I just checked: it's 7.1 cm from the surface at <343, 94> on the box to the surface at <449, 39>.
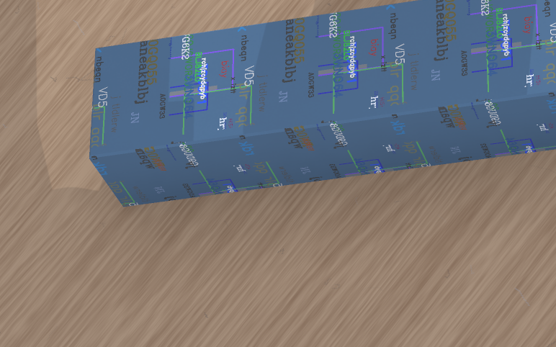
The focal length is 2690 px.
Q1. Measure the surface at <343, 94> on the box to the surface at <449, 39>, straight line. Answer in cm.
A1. 7.1 cm.

